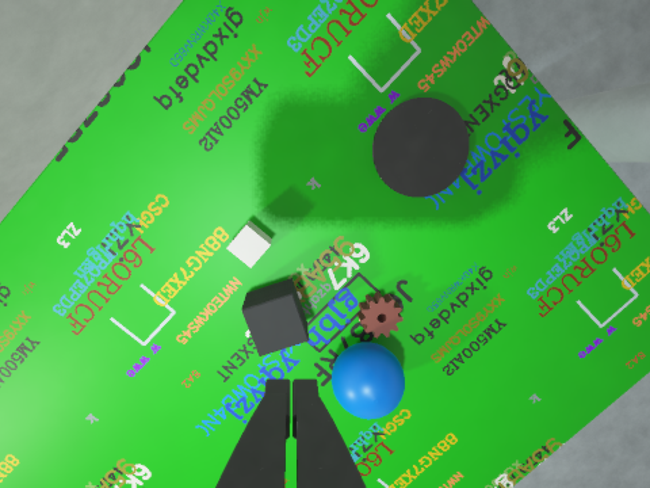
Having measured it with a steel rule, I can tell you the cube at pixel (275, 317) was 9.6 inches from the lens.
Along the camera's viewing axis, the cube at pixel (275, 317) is 9.6 inches out.
